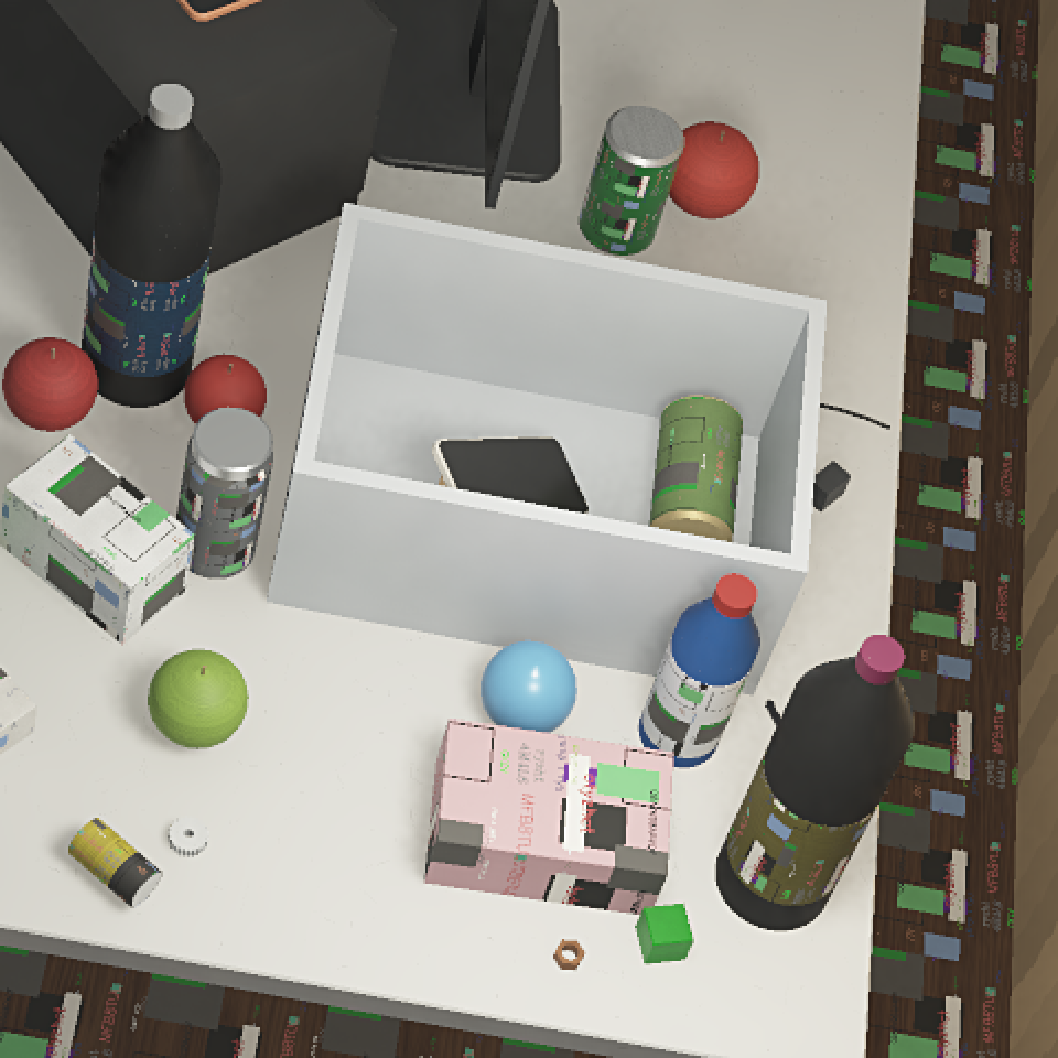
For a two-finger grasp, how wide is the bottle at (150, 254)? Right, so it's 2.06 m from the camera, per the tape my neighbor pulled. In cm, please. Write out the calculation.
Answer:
Depth = 206.0 cm, as given
Opposite edges: (92, 238), (208, 252)
Apparent size = √((208 - 92)² + (252 - 238)²) = 117 px
Focal length ≈ 3320 px
Physical size = depth × apparent size / focal length = 206.0 × 117 / 3320 = 7.3 cm
